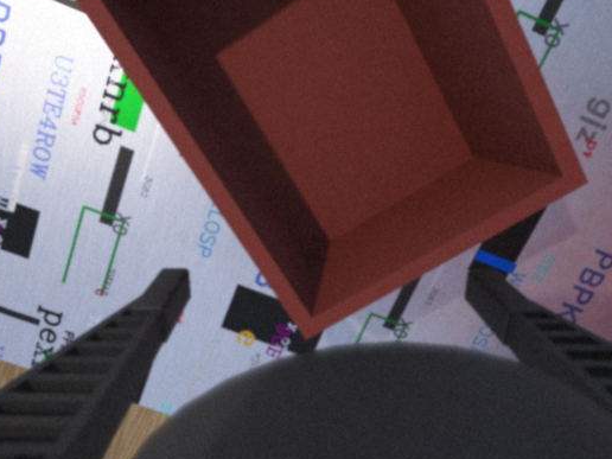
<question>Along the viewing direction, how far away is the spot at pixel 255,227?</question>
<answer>I'd say 15.9 cm.</answer>
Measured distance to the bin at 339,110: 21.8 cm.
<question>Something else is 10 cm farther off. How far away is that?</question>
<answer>It works out to 31.8 cm.</answer>
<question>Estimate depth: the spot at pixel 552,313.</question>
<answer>The camera is 11.4 cm from the spot at pixel 552,313.</answer>
